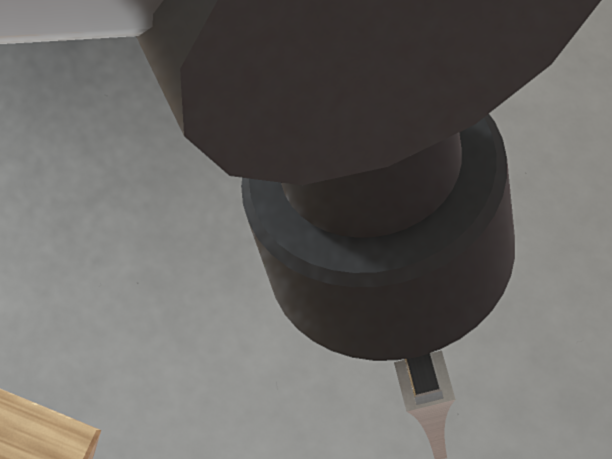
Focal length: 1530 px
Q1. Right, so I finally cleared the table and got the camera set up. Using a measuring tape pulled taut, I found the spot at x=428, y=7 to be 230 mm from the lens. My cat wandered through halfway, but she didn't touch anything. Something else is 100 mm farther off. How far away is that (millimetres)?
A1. 330 mm

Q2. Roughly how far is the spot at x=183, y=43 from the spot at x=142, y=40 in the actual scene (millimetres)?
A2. 23 mm

